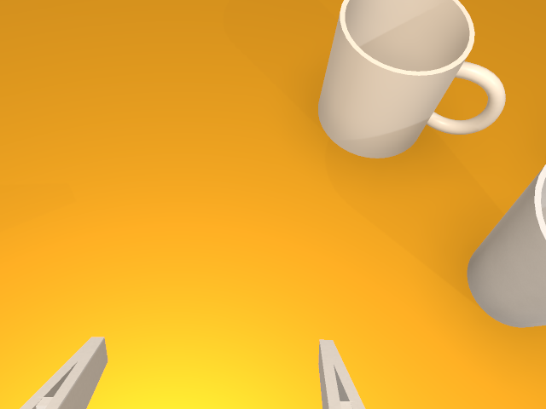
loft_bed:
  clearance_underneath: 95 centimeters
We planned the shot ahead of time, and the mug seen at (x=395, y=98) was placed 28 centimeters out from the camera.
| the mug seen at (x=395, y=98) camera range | 28 centimeters |
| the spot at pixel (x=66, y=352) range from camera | 27 centimeters |
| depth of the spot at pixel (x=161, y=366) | 27 centimeters |
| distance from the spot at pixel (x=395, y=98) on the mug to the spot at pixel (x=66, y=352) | 24 centimeters |
